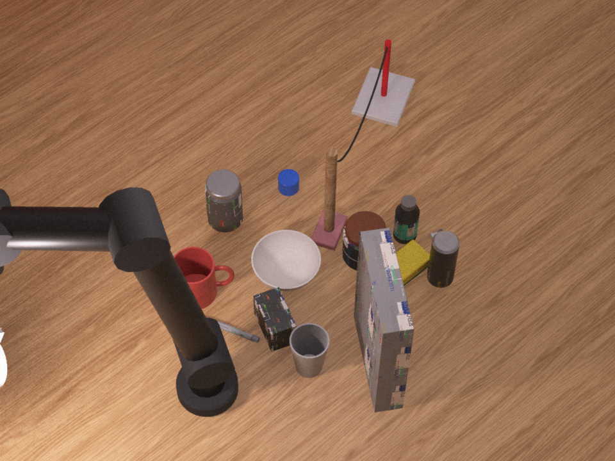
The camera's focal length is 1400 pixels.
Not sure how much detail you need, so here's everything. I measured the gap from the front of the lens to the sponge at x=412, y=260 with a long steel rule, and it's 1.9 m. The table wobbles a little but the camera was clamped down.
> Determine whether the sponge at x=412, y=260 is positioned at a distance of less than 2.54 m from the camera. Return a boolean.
True
